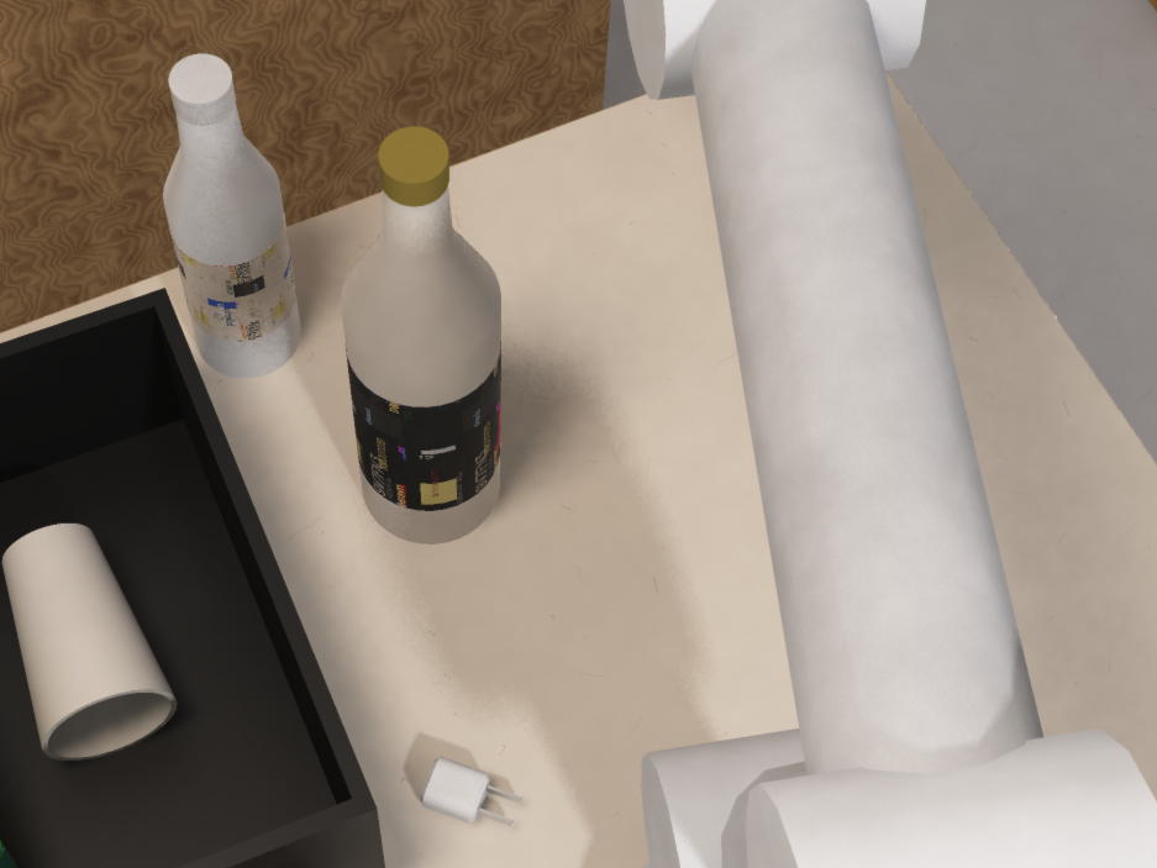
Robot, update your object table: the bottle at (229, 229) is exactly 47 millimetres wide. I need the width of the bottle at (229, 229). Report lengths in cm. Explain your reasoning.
Real size ≈ 4.7 cm (as stated)
No estimate is needed, so the answer is 4.7 cm.
